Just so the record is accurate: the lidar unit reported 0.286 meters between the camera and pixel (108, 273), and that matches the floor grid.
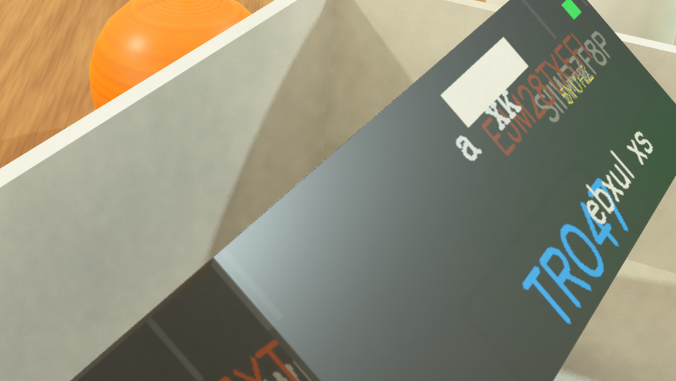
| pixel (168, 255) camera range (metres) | 0.31 |
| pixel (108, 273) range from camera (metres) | 0.286 |
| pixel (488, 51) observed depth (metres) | 0.243 |
